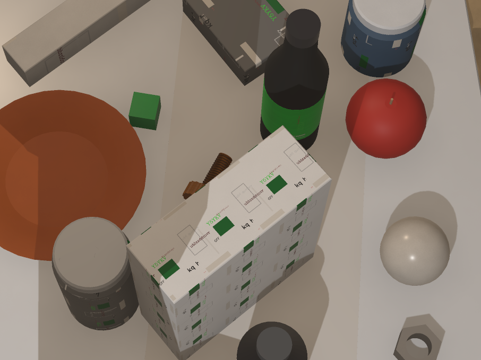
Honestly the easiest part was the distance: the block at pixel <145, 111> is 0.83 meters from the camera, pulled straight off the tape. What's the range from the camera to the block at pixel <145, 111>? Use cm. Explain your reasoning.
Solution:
Depth ≈ 83.0 cm (as stated)
Answer: 83.0 cm
